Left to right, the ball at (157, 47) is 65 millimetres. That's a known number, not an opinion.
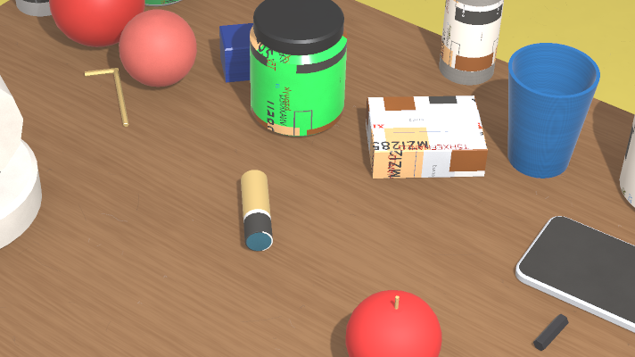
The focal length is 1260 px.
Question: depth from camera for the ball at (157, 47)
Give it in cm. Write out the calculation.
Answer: True span = 6.5 cm, as given
Endpoints: (119, 47), (196, 47)
Span in the image = 196 - 119 = 77 px
Distance from the camera = focal length * true span / span in the image = 1260 * 6.5 / 77 = 106.4 cm
